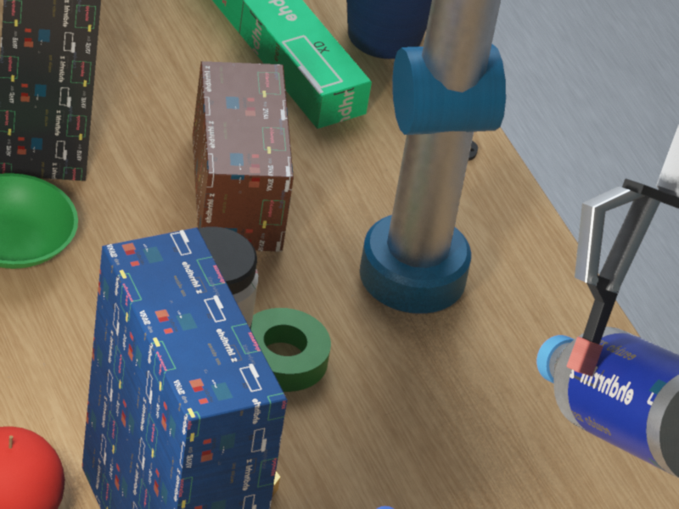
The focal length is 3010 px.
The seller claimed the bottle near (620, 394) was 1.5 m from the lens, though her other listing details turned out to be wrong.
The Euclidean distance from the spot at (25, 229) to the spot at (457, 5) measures 0.4 m.
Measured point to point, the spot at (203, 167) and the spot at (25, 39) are 0.16 m apart.
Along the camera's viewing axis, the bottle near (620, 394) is 1.72 m out.
